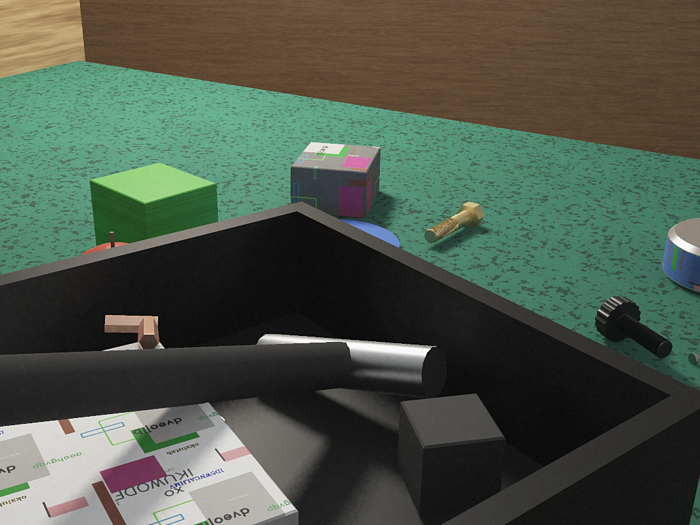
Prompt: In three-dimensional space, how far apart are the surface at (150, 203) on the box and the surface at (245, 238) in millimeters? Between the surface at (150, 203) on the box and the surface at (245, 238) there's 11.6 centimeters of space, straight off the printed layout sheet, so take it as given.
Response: 116mm

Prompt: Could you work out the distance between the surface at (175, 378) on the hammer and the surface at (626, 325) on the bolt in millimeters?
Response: ~317mm

